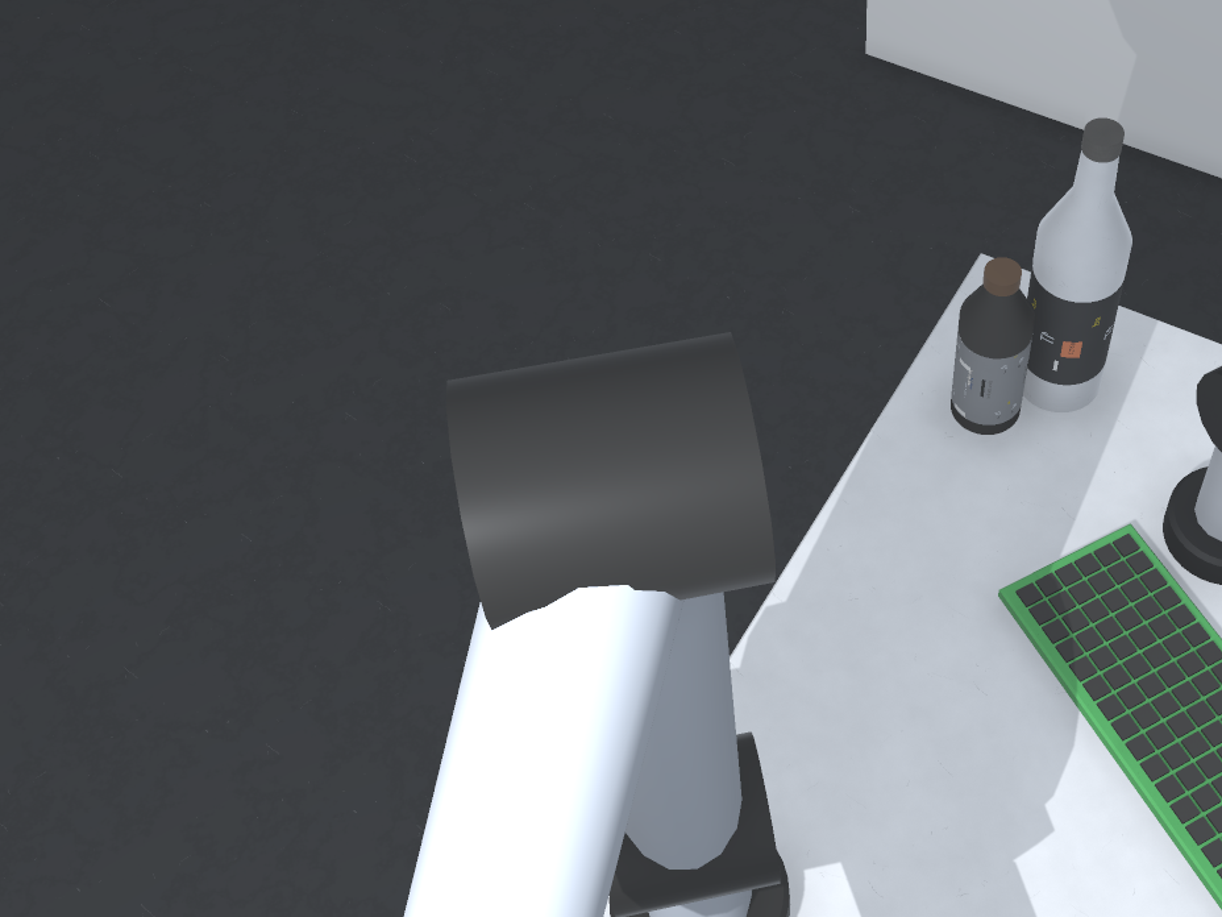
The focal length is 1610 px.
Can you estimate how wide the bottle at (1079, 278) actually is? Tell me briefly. For the bottle at (1079, 278), the width is 0.07 meters.
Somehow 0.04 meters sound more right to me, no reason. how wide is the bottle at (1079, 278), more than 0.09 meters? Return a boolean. false
